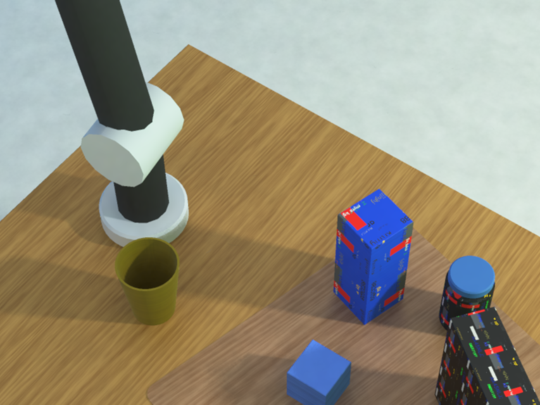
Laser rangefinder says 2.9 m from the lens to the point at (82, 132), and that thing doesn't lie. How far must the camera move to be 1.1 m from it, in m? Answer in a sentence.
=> Going by the figure you gave, it's 1.8 m.
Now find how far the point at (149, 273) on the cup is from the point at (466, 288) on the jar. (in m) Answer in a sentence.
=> I get 0.45 m.
